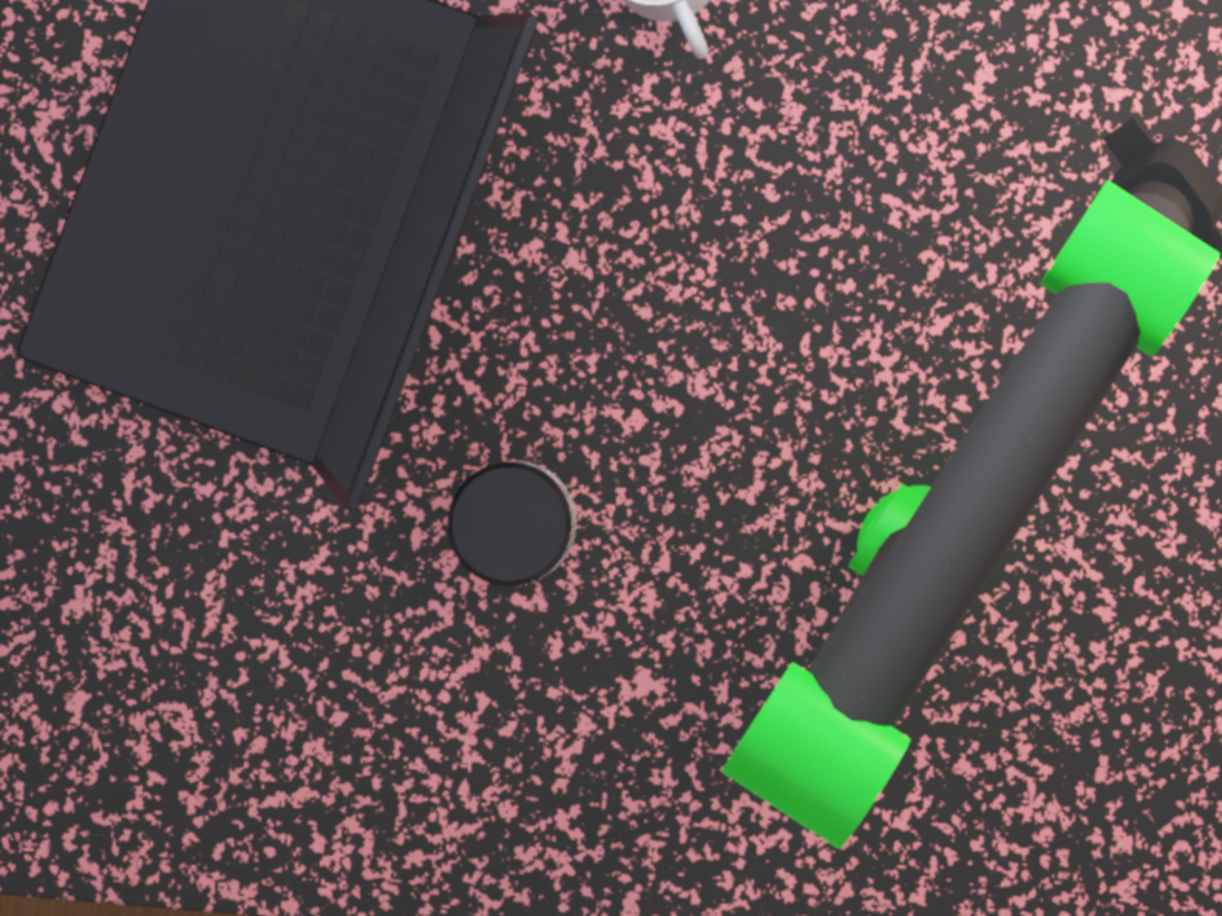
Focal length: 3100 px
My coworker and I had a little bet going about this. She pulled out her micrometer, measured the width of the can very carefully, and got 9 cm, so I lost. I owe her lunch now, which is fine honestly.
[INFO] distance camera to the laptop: 223 cm
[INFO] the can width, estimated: 9 cm
